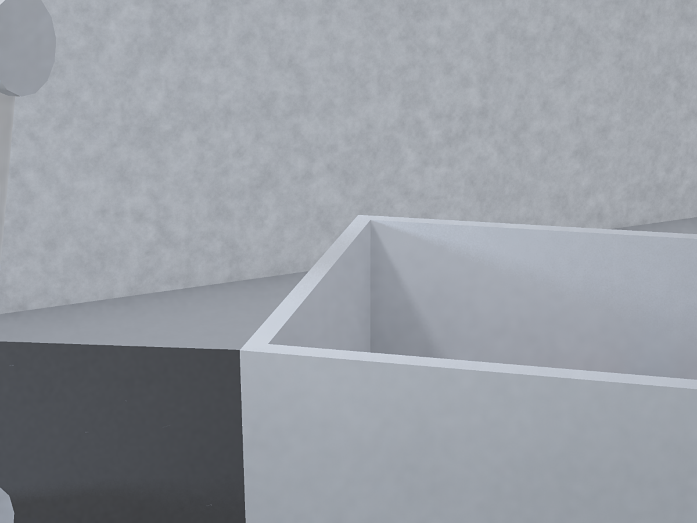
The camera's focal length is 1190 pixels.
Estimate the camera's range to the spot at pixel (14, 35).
25.8 inches
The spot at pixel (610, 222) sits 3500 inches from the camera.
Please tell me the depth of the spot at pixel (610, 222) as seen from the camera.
Roughly 200.6 inches. The 3500 inches figure must have the wrong number or unit.
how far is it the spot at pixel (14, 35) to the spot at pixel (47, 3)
134.7 inches
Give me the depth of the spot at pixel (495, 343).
37.2 inches
